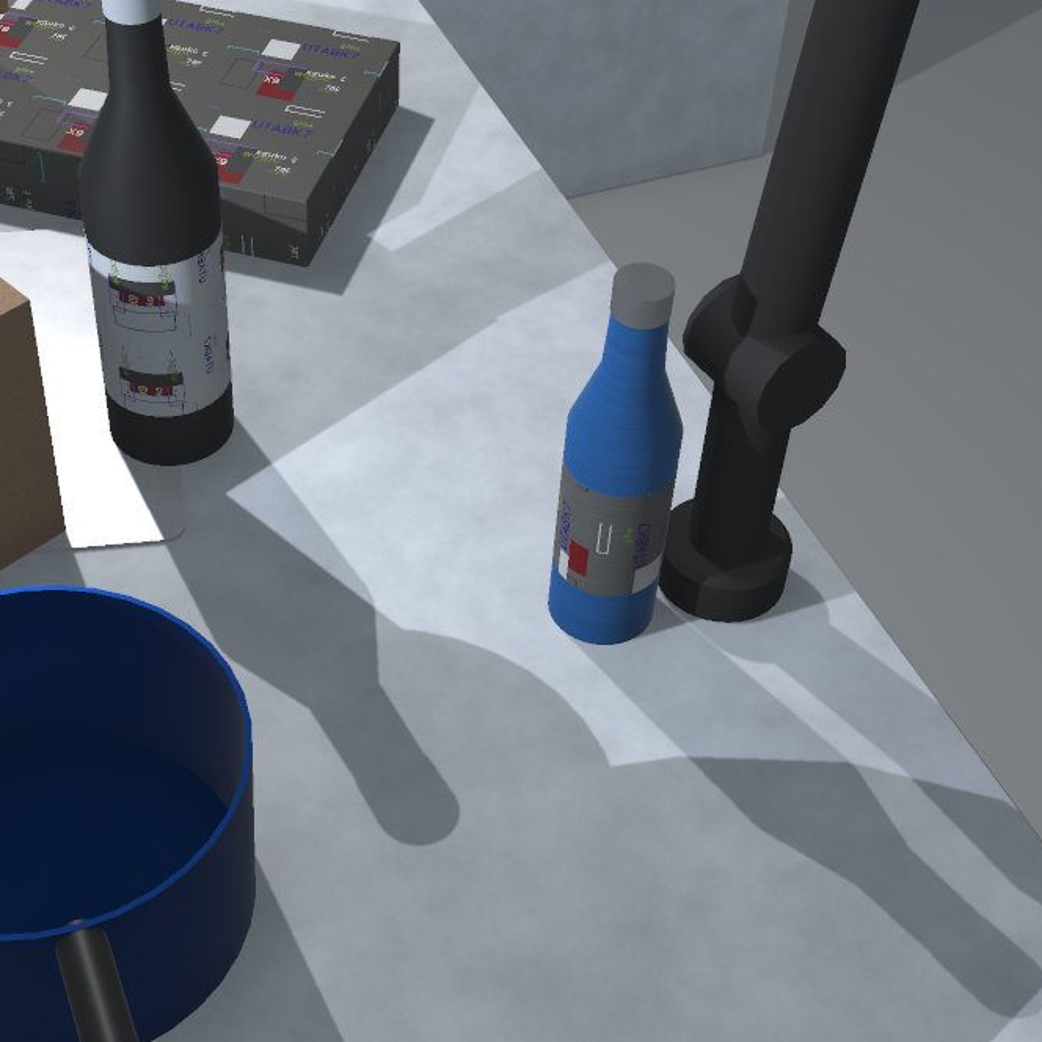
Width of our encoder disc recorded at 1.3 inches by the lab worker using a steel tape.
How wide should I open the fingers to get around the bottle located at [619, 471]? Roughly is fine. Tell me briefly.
For the bottle located at [619, 471], the width is 2 inches.
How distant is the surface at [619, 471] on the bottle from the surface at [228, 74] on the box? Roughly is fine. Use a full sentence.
In the real scene, the surface at [228, 74] on the box and the surface at [619, 471] on the bottle are separated by 21 inches, point to point.
